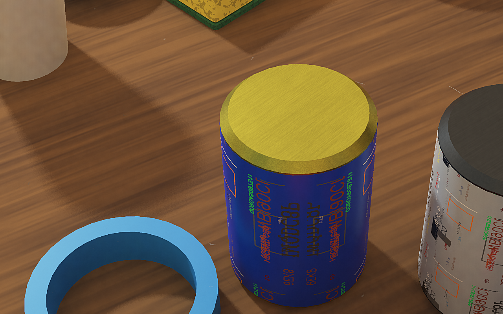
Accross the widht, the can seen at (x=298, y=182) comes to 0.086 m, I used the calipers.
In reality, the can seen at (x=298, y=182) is 0.086 m wide.
